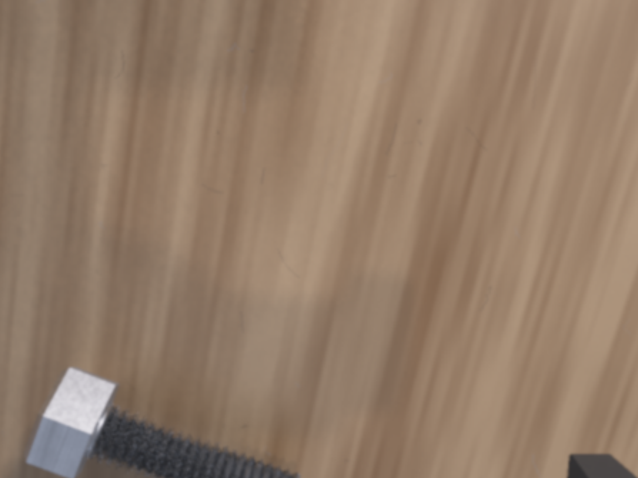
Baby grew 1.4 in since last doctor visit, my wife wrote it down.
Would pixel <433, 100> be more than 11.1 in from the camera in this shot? no
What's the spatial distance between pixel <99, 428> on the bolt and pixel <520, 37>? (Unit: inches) ~5.6 in
